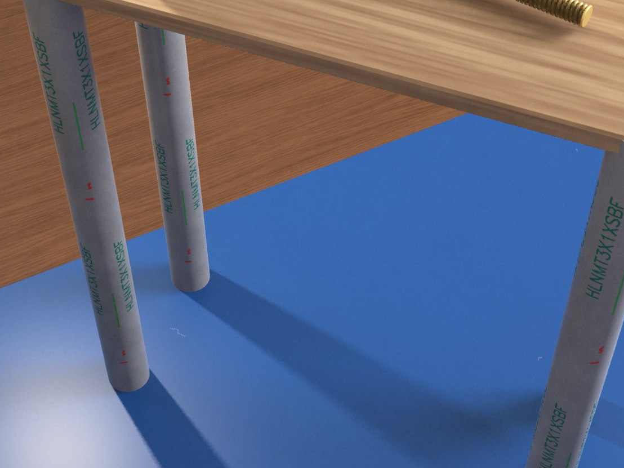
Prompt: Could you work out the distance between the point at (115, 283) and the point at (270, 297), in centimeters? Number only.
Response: 12.5

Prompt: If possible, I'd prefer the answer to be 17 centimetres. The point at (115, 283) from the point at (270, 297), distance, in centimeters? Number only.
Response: 12.5

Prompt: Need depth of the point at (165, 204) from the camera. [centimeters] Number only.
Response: 60.8

